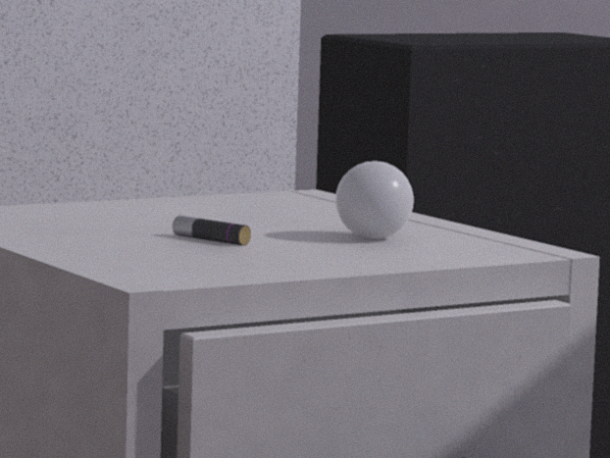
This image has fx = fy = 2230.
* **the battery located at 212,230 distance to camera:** 1.118 meters
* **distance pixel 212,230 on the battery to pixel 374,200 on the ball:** 0.083 meters
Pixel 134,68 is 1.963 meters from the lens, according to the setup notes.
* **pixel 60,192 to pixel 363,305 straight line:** 0.902 meters
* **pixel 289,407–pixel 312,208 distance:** 0.268 meters
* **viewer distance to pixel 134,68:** 1.963 meters
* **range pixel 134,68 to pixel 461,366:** 0.919 meters
